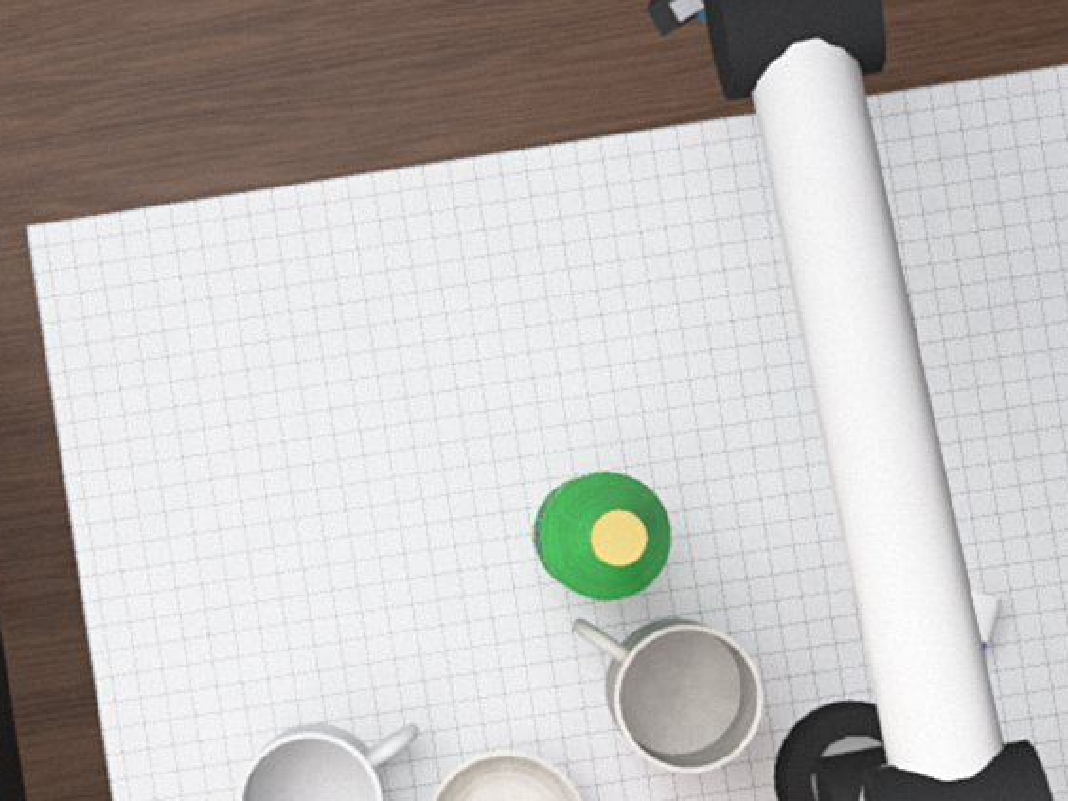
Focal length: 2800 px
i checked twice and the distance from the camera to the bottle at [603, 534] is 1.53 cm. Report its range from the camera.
That 1.53 cm doesn't fit this picture. I'd estimate 1.53 meters.
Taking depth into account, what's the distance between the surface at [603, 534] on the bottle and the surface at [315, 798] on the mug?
Around 0.38 meters, point to point.
